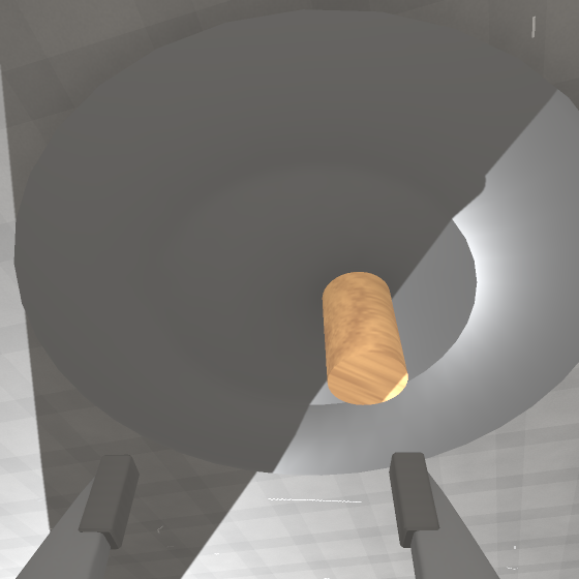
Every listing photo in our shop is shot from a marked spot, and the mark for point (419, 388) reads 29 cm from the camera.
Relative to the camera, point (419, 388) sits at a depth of 29 cm.
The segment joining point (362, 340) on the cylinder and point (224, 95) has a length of 10.6 cm.
